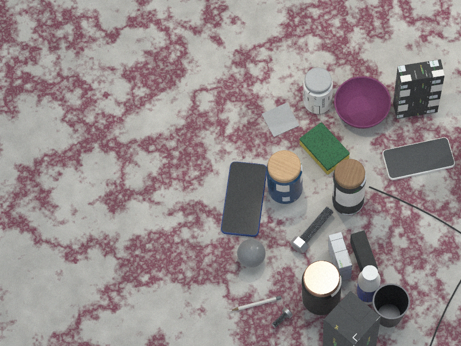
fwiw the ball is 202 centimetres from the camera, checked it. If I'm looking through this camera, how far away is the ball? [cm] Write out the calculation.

Distance from the camera = 202.0 cm (from the question)
There's nothing to calculate: the depth is 202.0 cm.
